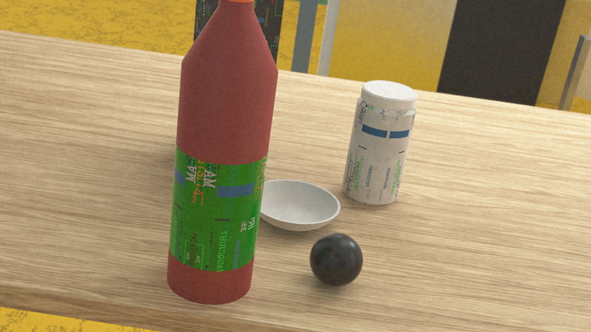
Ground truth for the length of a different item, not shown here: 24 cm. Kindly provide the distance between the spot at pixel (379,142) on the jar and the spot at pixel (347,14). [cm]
241 cm
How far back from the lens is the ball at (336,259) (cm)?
76 cm
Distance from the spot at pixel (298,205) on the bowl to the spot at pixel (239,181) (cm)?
26 cm
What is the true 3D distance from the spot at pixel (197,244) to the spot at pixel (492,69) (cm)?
332 cm
